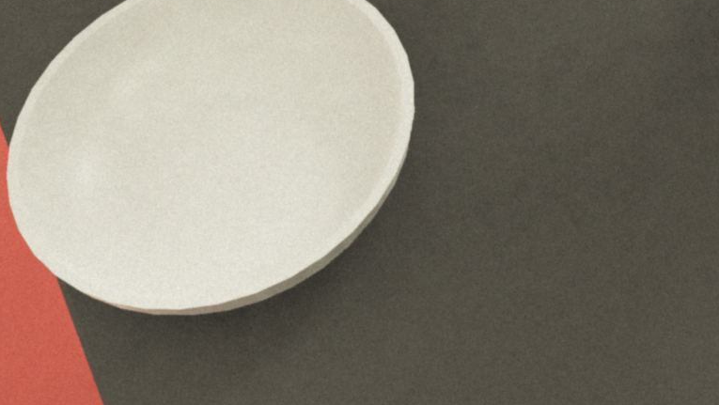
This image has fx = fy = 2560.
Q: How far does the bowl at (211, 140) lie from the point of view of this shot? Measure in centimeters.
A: 68.4 cm
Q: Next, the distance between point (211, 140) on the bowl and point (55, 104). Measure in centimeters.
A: 4.3 cm
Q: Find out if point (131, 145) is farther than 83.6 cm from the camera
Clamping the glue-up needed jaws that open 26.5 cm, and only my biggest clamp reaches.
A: no
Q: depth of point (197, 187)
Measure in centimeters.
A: 67.6 cm
